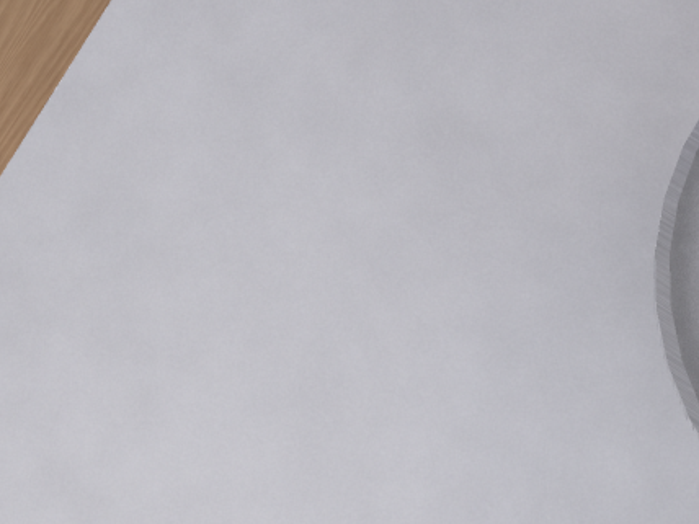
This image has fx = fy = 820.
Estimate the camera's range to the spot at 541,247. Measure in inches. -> 9
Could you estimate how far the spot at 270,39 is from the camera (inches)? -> 10
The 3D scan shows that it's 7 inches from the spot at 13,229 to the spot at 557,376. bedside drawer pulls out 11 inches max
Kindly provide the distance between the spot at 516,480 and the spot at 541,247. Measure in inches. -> 3
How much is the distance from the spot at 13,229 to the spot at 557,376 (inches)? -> 7
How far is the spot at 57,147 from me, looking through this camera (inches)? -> 11
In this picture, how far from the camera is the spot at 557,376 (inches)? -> 9
